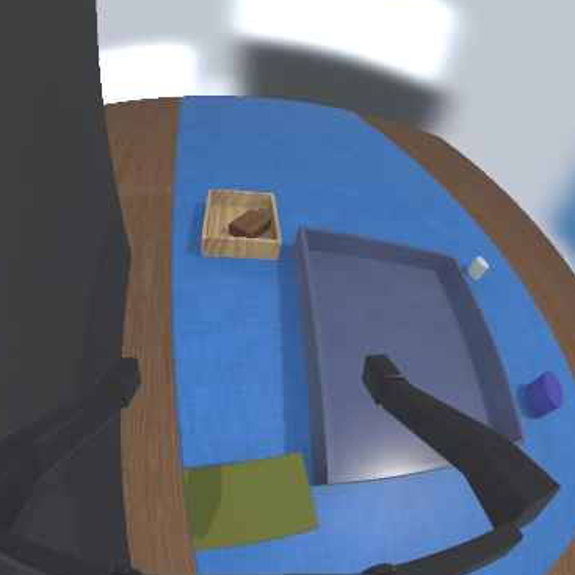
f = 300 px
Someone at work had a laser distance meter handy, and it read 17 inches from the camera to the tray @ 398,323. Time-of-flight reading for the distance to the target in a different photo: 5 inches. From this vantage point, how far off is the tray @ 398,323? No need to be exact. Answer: 17 inches.
